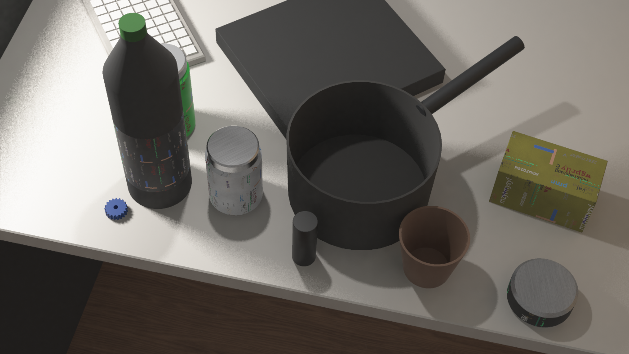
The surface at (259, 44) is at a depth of 1448 millimetres.
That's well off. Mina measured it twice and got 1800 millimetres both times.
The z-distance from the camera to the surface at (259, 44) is 1800 millimetres.
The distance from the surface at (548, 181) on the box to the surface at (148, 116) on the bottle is 649 millimetres.
